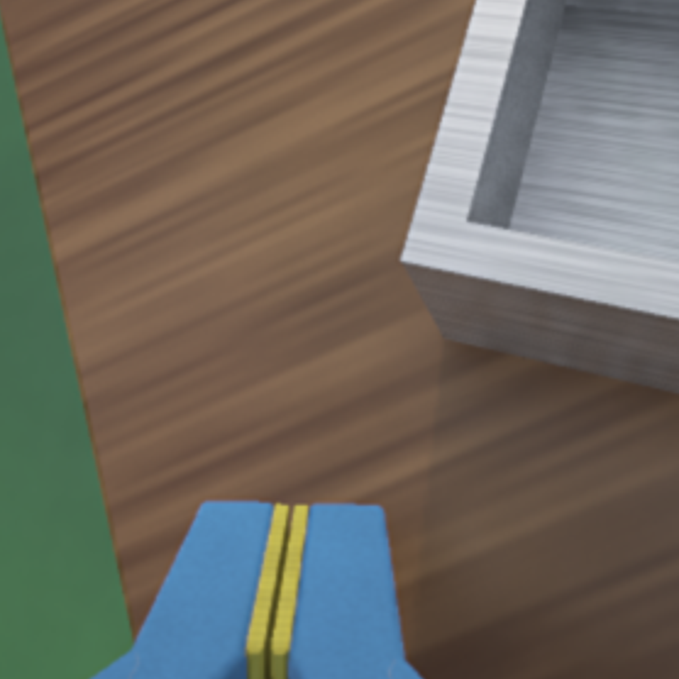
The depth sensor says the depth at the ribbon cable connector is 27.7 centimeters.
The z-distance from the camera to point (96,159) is 16 centimeters.
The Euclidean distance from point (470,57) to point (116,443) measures 8.9 centimeters.
